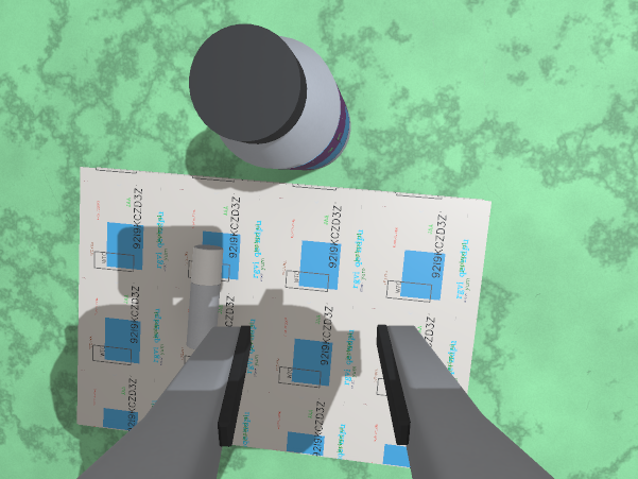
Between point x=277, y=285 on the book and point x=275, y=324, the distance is 2 cm.
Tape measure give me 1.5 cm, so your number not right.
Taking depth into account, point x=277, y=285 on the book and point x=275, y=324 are 1.5 cm apart.
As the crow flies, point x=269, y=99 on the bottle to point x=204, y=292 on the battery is 10 cm.
